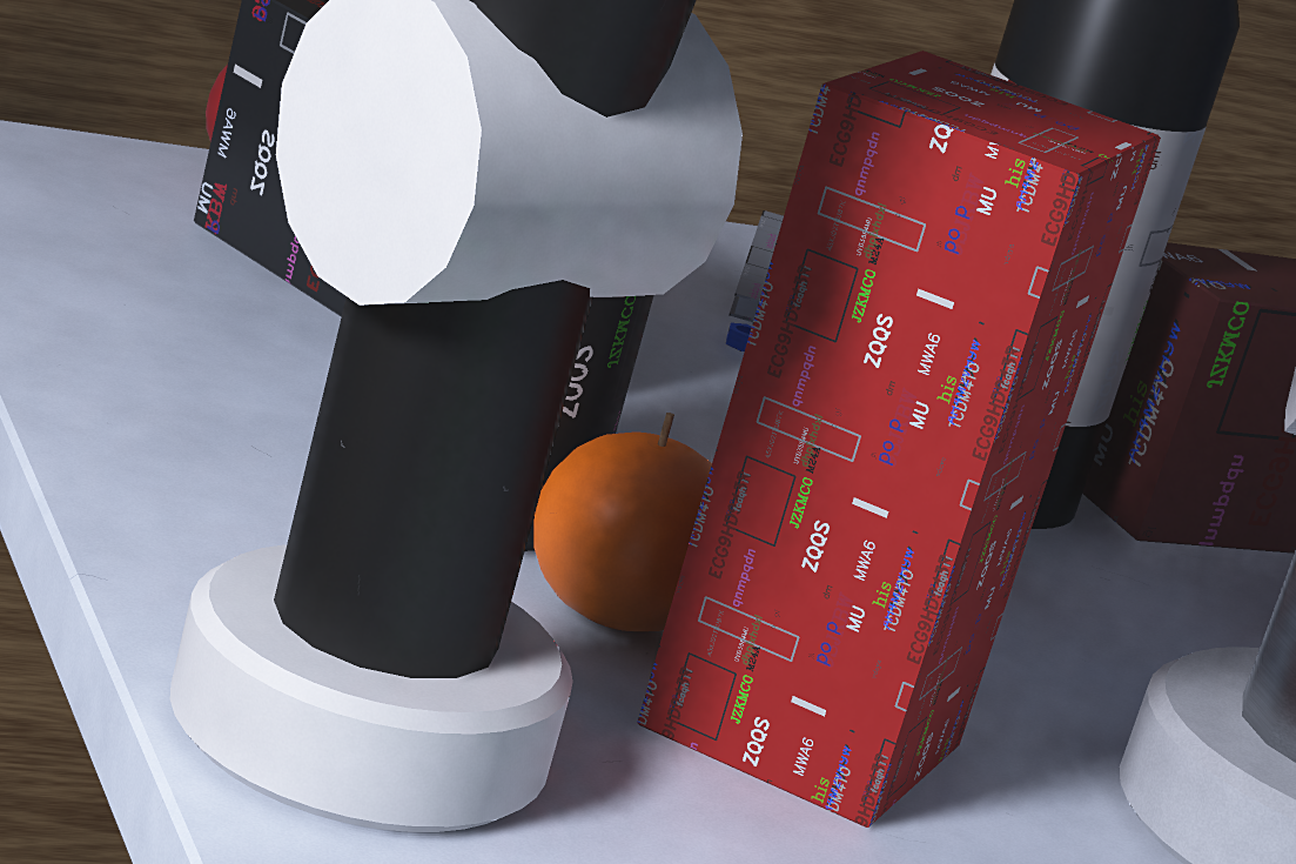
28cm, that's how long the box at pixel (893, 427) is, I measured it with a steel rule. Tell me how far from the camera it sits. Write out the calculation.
Real span ≈ 28.0 cm (from the question)
Endpoints: (768, 783), (1001, 79)
Span in pixels = √((1001 − 768)² + (783 − 79)²) = 742 px
Focal length ≈ 3240 px
Distance from the camera = focal length × real span ÷ span in pixels = 3240 × 28.0 ÷ 742 = 122.3 cm
